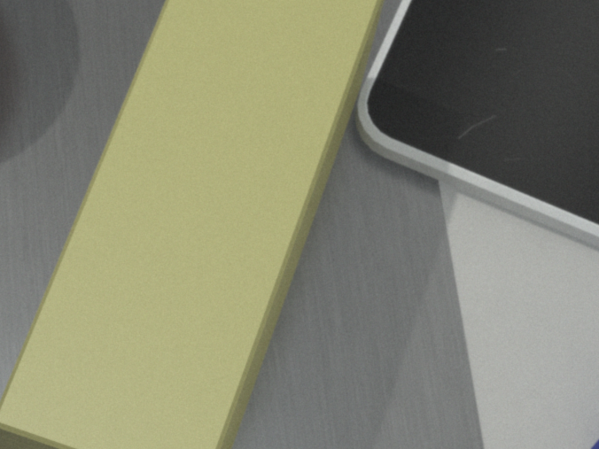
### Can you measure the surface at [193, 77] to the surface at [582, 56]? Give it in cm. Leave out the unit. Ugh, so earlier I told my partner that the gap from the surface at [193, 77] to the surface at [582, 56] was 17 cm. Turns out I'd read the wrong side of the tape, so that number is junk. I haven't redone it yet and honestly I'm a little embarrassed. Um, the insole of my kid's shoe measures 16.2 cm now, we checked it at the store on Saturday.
11.2

